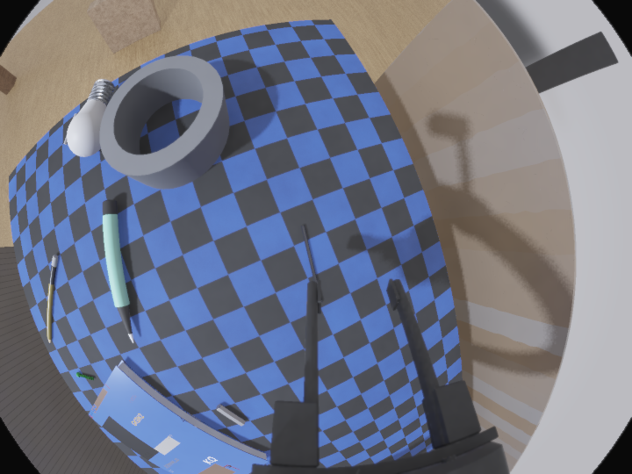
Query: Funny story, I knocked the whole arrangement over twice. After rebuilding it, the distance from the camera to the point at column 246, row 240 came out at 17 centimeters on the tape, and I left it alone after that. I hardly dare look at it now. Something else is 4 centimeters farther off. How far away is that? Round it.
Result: 21 centimeters
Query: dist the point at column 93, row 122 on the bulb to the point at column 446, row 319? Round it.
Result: 40 centimeters
